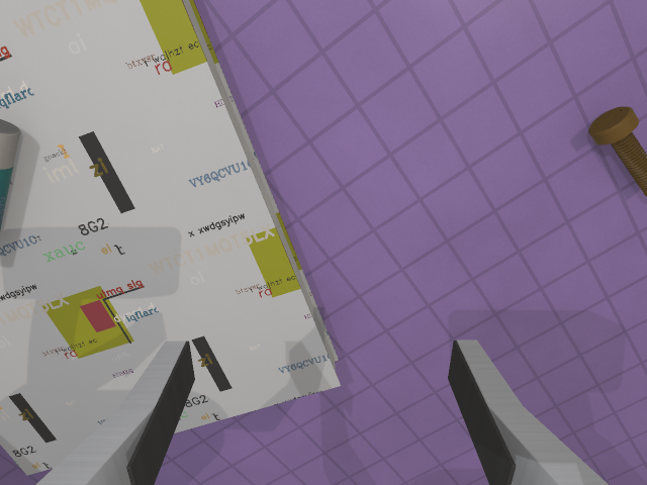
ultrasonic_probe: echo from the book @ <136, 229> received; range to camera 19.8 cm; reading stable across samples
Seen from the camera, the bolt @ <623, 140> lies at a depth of 19.7 cm.
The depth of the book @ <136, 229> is 19.8 cm.
